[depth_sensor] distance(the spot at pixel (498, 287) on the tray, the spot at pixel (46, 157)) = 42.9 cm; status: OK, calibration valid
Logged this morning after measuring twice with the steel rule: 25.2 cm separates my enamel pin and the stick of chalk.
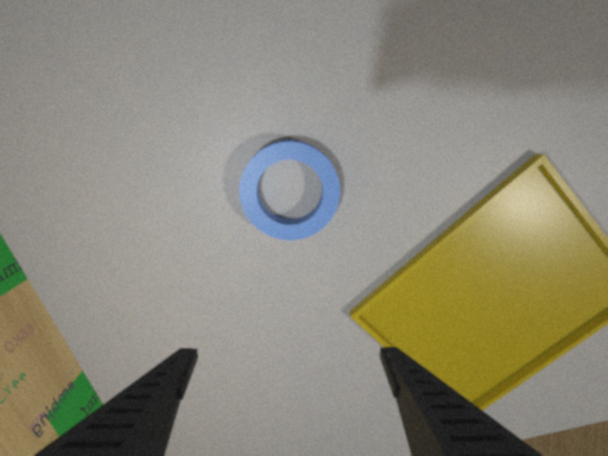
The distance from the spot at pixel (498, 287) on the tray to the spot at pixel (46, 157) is 42.9 cm.
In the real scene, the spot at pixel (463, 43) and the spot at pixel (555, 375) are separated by 35.7 cm, point to point.
